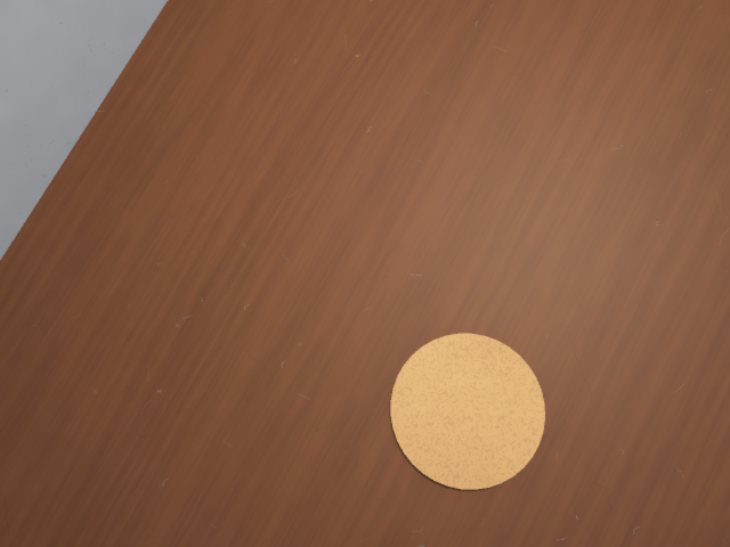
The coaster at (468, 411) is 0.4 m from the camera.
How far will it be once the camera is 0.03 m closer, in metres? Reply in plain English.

It works out to 0.37 m.

